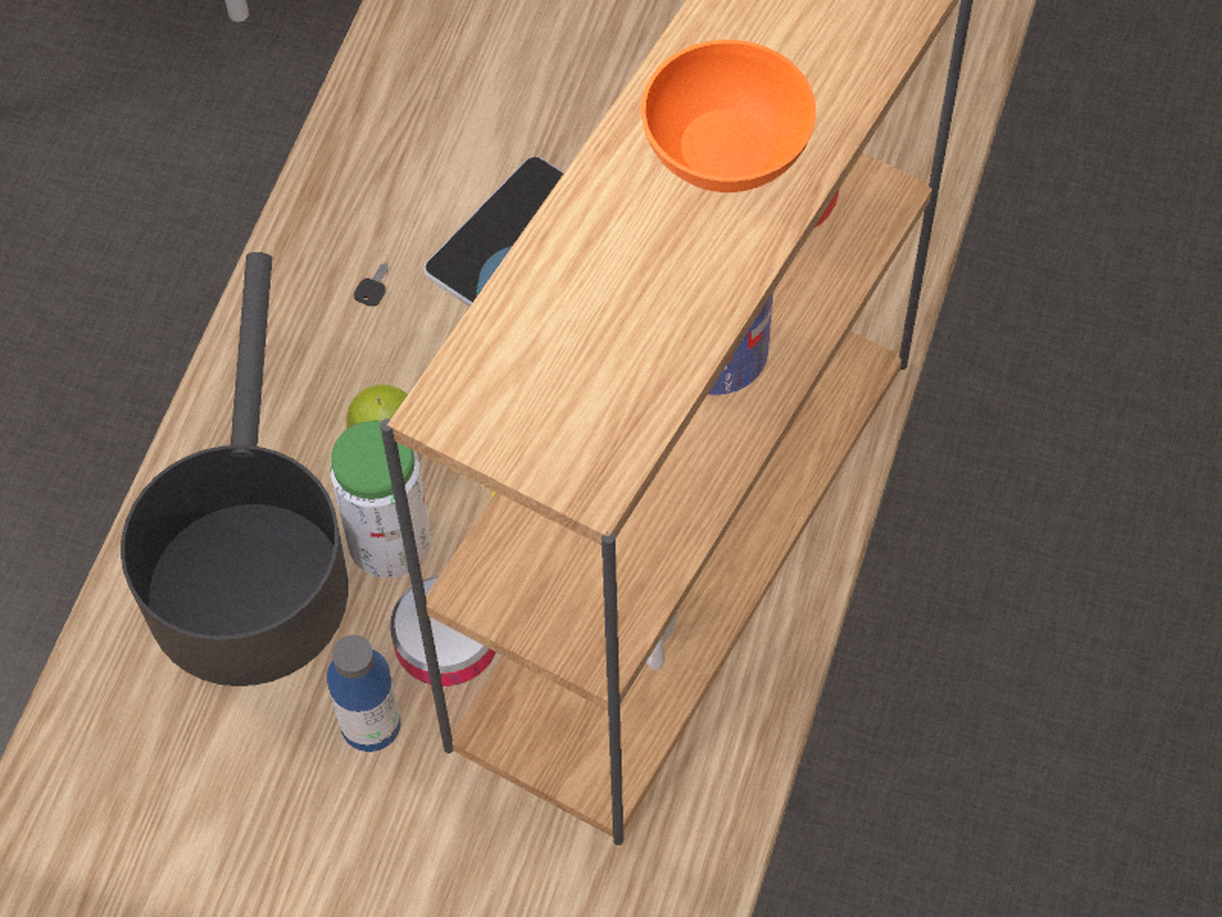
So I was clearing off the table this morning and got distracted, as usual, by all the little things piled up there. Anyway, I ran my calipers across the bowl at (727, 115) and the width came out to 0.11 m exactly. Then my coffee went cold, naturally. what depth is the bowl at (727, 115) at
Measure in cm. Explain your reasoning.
Physical span ≈ 11.0 cm (as stated)
Edges: (642, 116), (814, 116)
Apparent span = 814 - 642 = 172 px
Focal length ≈ 2430 px
Depth = focal length · physical span / apparent span = 2430 · 11.0 / 172 = 155.4 cm
